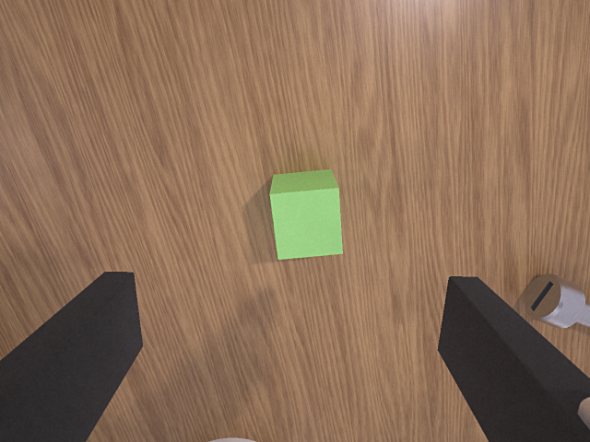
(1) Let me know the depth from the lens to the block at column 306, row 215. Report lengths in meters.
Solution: 0.195 m.
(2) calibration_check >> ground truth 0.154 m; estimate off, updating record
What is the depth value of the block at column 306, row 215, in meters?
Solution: 0.154 m.
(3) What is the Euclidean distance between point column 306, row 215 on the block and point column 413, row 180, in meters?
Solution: 0.06 m.
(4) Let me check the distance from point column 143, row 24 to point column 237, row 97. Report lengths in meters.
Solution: 0.046 m.
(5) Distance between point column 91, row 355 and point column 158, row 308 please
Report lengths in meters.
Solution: 0.15 m.
